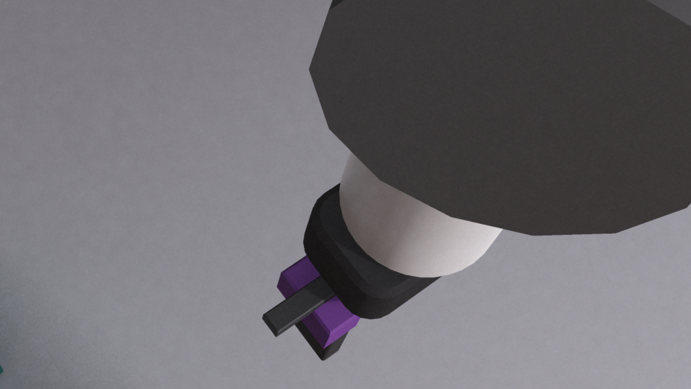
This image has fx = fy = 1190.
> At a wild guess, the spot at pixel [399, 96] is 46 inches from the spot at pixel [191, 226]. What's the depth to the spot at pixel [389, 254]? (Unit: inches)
Around 15 inches.
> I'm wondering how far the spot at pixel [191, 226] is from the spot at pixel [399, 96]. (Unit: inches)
Around 63 inches.
